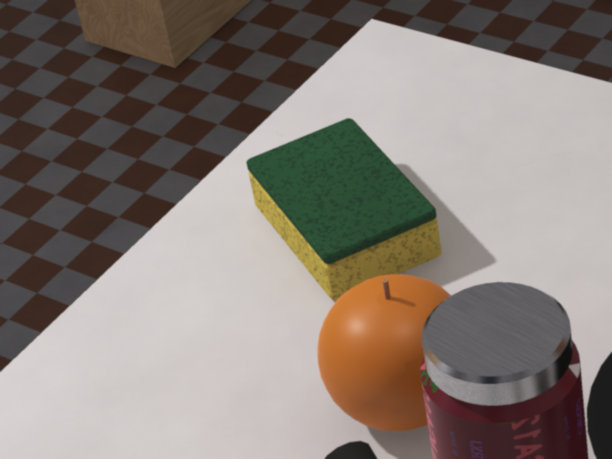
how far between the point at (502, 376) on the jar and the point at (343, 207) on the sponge About 27.3 centimeters.
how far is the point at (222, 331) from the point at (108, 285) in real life About 7.5 centimeters.
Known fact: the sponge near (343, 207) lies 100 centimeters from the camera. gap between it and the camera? 100 centimeters.
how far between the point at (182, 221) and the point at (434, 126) About 14.4 centimeters.
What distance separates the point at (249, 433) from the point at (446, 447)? About 17.5 centimeters.
